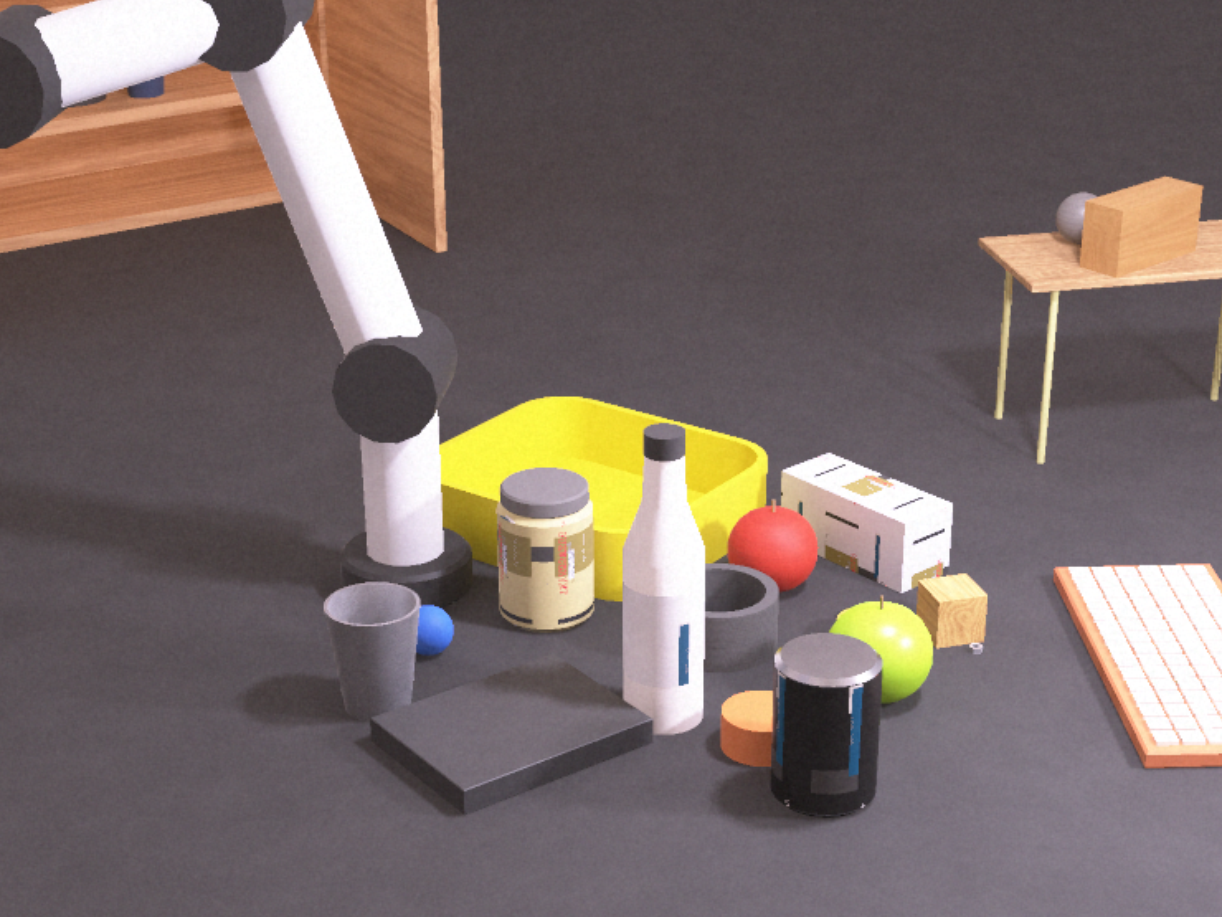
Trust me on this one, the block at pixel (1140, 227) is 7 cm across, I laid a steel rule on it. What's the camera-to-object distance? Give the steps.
Actual size ~ 7.0 cm (from the question)
Endpoints: (1129, 189), (1153, 264)
Size in pixels = sqrt((1153 - 1129)**2 + (264 - 189)**2) = 79 px
Focal length ~ 2230 px
Depth = focal length * actual size / size in pixels = 2230 * 7.0 / 79 = 197.6 cm
